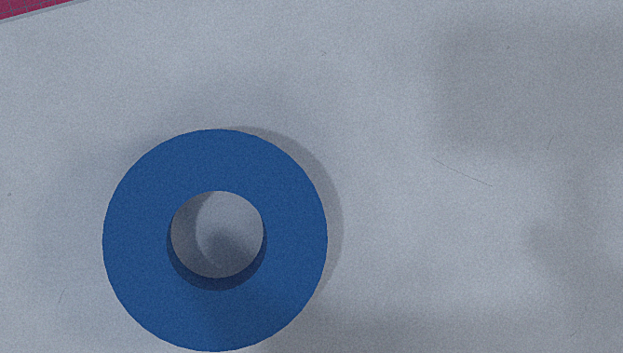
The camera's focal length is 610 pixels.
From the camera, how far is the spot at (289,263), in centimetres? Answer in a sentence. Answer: It's 19.8 cm away.
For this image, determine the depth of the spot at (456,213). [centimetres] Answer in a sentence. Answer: I'd say 22.6 cm.
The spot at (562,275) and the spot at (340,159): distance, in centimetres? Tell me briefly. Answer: 9.5 cm or so.
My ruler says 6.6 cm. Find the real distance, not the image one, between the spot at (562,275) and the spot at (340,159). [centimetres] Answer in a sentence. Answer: I'll go with the given 6.6 cm.
